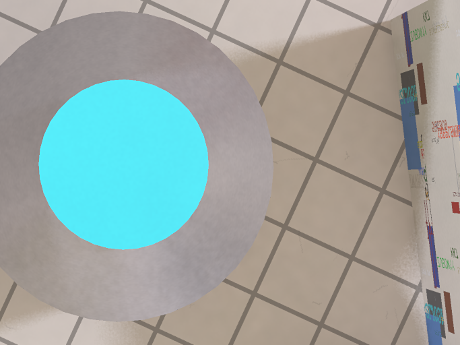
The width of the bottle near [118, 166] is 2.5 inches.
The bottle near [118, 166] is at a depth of 9.3 inches.
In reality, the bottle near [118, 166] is 2.5 inches wide.
